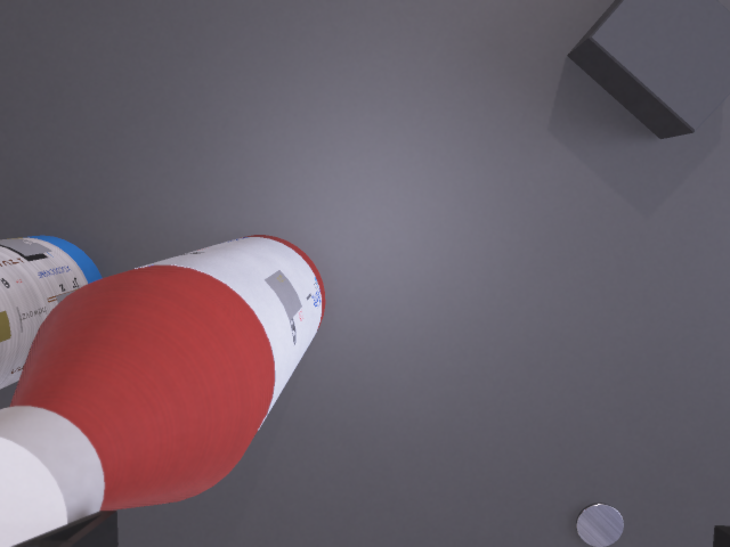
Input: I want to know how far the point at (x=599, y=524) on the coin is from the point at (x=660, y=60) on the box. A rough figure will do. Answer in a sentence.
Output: A string stretched from the point at (x=599, y=524) on the coin to the point at (x=660, y=60) on the box would measure 9 inches.
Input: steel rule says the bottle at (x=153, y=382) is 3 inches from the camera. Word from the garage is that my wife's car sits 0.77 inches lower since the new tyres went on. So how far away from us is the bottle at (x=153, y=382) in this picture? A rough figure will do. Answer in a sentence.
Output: The depth of the bottle at (x=153, y=382) is 3 inches.
